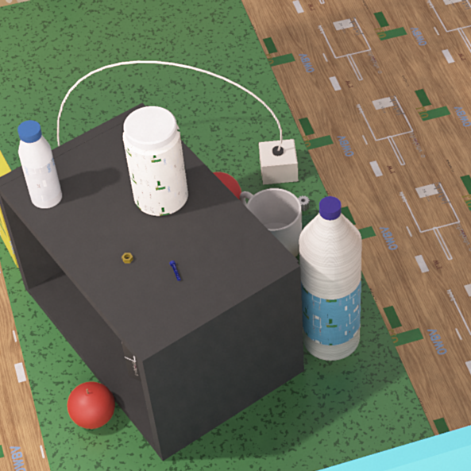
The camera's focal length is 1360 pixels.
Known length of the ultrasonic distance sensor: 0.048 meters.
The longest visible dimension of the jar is 0.16 meters.
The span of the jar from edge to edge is 0.07 meters.
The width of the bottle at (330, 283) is 0.08 meters.
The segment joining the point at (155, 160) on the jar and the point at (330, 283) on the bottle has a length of 0.3 meters.
